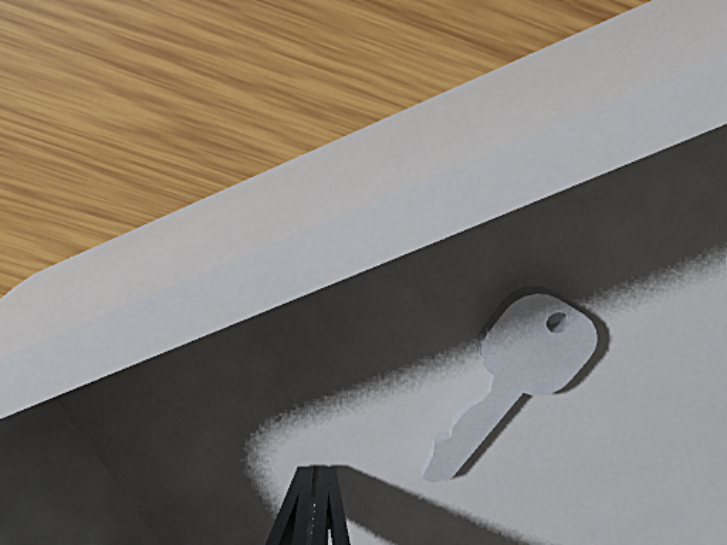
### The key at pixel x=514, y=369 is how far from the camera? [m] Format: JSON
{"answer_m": 0.122}

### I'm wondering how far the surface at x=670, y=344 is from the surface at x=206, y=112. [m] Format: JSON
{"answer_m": 0.091}

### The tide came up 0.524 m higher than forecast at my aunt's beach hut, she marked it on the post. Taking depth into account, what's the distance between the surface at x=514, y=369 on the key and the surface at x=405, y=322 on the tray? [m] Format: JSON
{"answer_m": 0.021}

